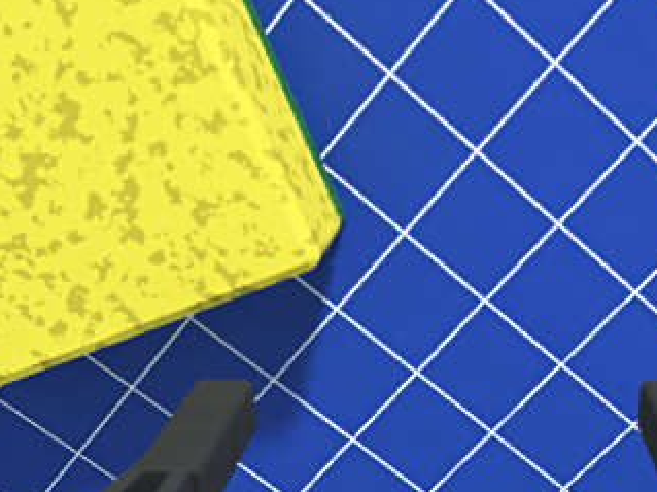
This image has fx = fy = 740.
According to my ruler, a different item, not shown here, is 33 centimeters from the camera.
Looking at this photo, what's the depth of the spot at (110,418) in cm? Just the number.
18.9
